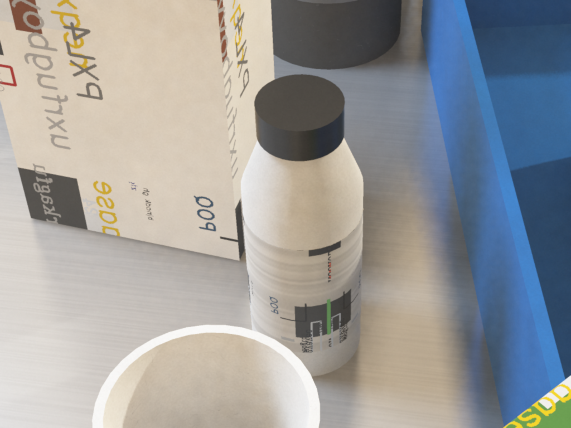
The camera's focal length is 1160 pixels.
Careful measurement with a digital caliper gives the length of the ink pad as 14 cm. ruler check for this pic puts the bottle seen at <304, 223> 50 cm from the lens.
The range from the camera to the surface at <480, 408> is 56 cm.
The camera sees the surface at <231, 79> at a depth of 56 cm.
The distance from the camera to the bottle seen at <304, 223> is 50 cm.
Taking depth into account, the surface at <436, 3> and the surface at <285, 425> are 33 cm apart.
